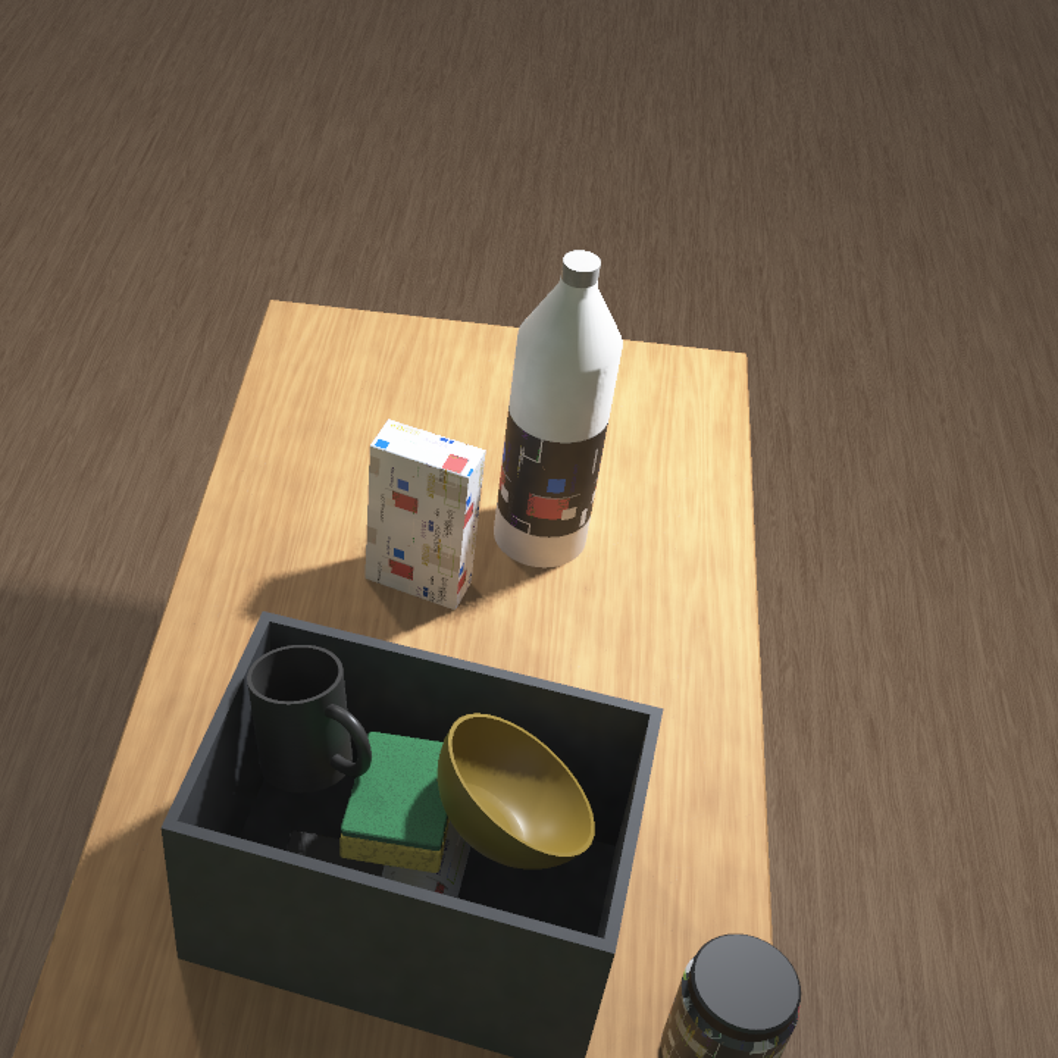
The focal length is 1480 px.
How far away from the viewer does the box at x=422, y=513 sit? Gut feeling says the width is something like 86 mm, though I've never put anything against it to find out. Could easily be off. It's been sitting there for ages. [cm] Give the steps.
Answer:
Actual size: about 9.7 cm
Endpoints: (368, 508), (476, 520)
Size in the image = sqrt((476 - 368)^2 + (520 - 508)^2) = 109 px
Depth = focal length * actual size / size in the image = 1480 * 9.7 / 109 = 131.7 cm
